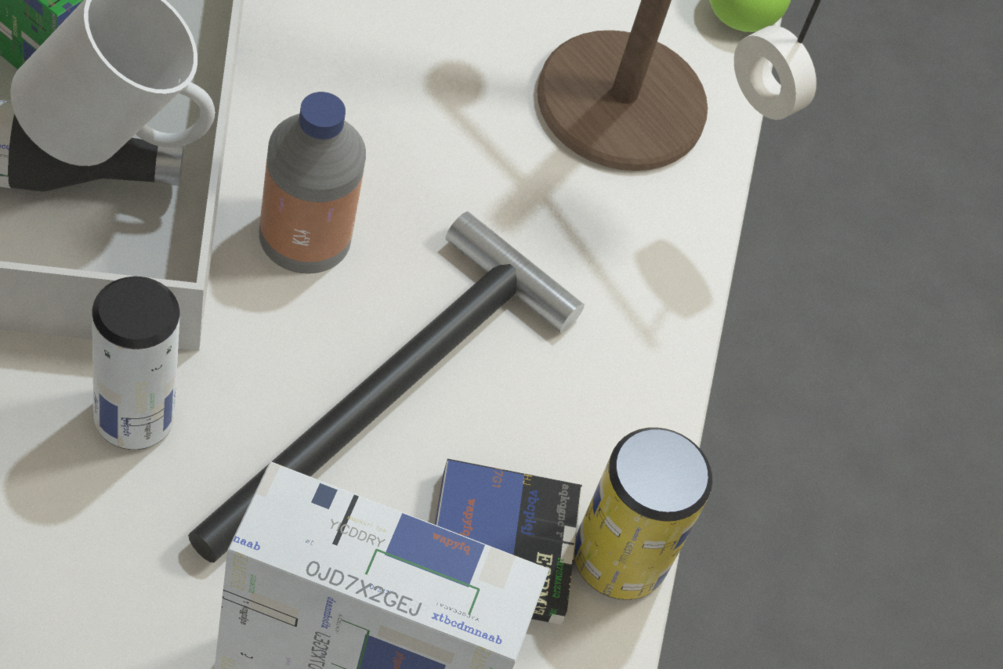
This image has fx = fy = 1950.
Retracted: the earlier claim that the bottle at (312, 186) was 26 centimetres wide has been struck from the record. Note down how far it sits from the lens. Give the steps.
Real span ~ 6.5 cm
Endpoints: (265, 176), (360, 188)
Span in pixels = sqrt((360 - 265)**2 + (188 - 176)**2) = 96 px
Distance = focal length * real span / span in pixels = 1950 * 6.5 / 96 = 132.0 cm
